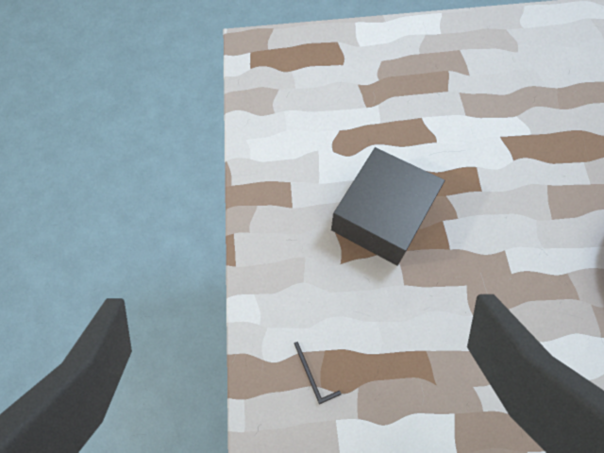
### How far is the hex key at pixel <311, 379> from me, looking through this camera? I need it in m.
0.48 m

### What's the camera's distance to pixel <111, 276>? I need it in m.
1.415 m

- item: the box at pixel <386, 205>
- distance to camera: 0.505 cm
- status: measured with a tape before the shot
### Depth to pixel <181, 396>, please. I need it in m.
1.282 m

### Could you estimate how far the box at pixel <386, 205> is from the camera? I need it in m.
That 0.505 cm doesn't fit this picture. I'd estimate 0.505 m.

